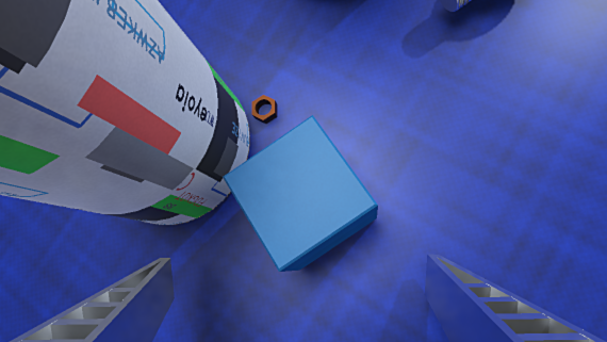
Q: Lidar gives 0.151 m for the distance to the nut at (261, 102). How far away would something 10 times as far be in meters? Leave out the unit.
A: 1.51
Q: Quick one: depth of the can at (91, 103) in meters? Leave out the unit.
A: 0.069
